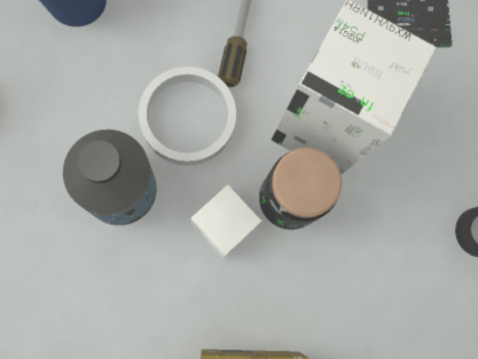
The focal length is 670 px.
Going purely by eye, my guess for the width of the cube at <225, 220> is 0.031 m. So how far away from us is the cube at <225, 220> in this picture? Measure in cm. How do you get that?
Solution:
Physical size ≈ 4.5 cm
Endpoints: (206, 238), (244, 203)
Size in pixels = √((244 − 206)² + (238 − 203)²) = 52 px
Depth = focal length × physical size ÷ size in pixels = 670 × 4.5 ÷ 52 = 58.0 cm
